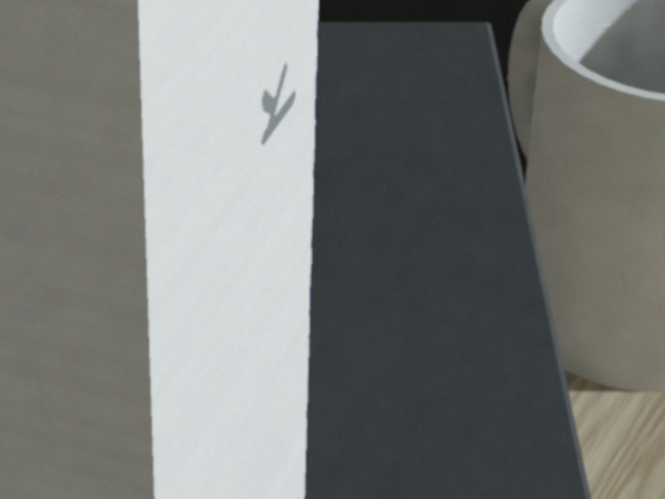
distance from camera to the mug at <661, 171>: 494 mm.
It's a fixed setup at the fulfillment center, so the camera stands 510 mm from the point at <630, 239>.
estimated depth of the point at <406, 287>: 306 mm.
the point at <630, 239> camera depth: 510 mm.
